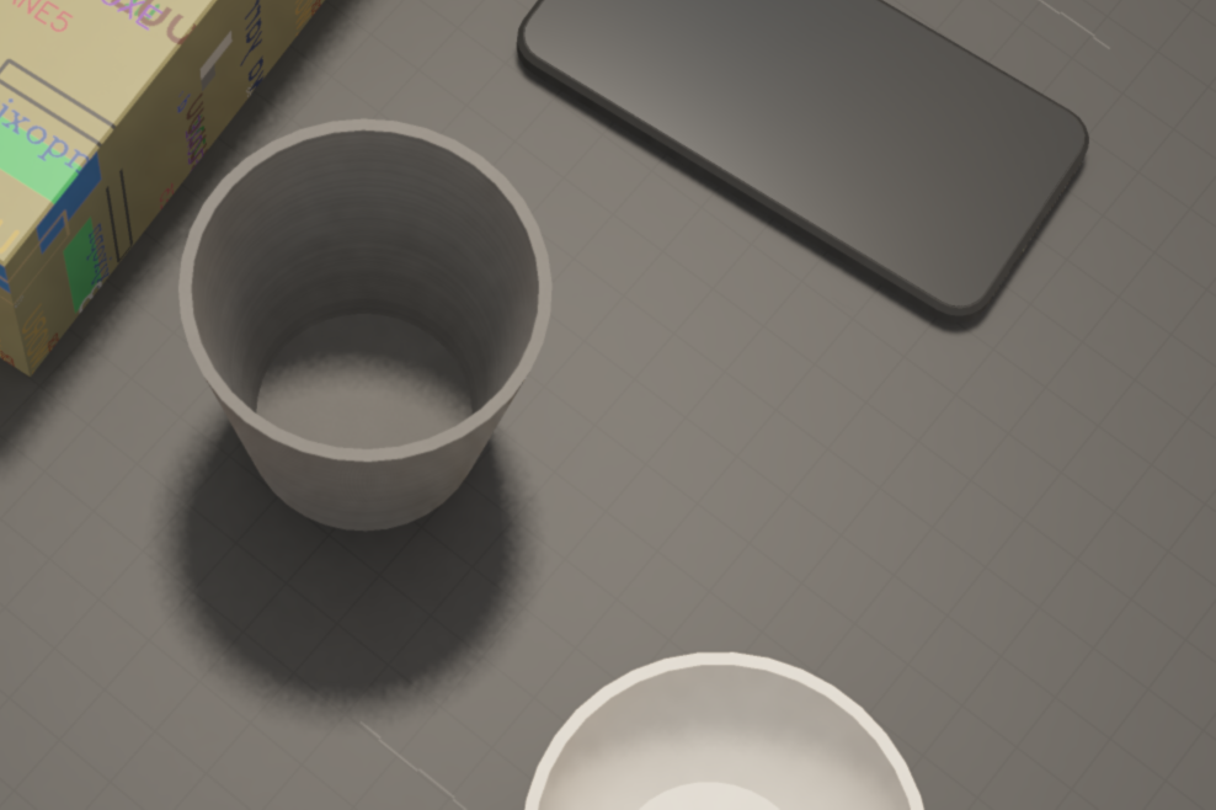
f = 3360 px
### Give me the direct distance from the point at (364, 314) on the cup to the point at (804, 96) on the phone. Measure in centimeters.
approximately 13.3 cm

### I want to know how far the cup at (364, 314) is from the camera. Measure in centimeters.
approximately 87.6 cm

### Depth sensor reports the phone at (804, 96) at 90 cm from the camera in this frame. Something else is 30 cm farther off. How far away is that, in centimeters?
120 cm

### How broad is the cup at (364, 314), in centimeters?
approximately 8.7 cm

